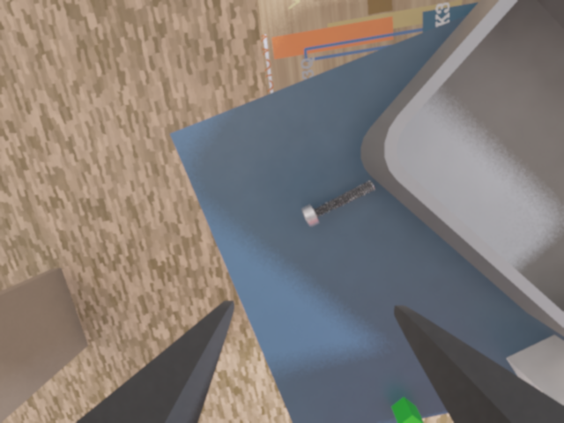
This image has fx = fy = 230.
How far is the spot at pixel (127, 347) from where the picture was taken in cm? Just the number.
113
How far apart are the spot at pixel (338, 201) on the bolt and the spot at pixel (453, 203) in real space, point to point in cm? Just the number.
10.2
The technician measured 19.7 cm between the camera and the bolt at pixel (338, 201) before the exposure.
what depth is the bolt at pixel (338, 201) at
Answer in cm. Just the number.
19.7
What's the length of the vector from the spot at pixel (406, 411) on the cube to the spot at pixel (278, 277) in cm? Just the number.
19.5
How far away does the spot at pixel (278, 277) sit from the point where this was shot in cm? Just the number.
22.9
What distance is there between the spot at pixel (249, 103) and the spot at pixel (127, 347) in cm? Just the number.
140.8
